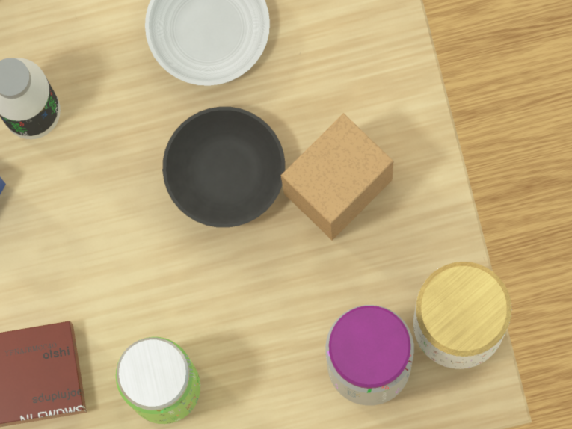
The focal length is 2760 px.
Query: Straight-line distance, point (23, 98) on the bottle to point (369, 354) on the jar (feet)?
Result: 1.1
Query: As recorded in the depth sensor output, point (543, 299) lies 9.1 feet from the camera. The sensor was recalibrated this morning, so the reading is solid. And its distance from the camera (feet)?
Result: 9.1
